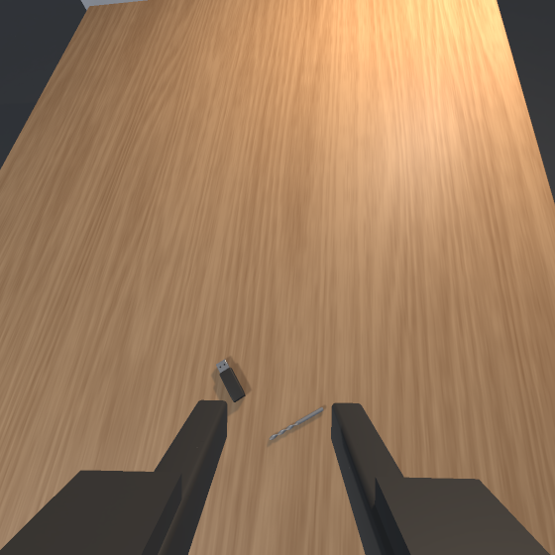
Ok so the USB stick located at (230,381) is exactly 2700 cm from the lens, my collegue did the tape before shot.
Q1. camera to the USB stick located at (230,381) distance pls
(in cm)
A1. I think there's been a mix-up: it looks like 38.3 cm, not 2700 cm.

